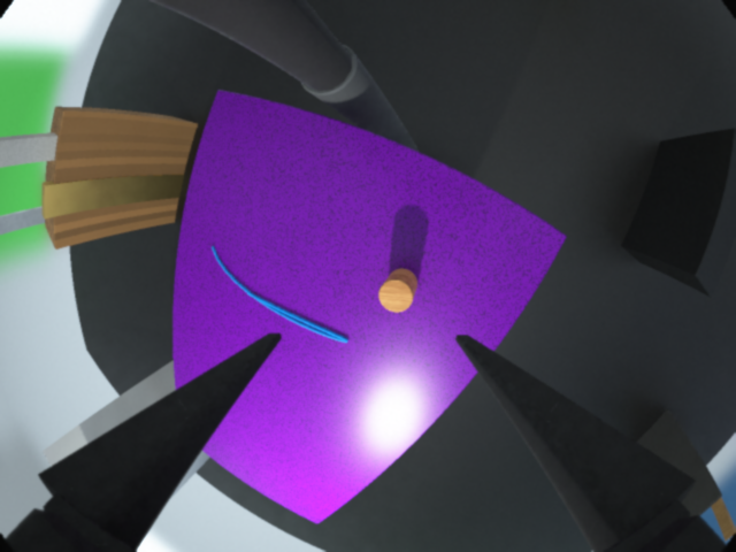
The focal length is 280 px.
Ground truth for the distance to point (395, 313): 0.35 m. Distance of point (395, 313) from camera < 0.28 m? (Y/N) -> N
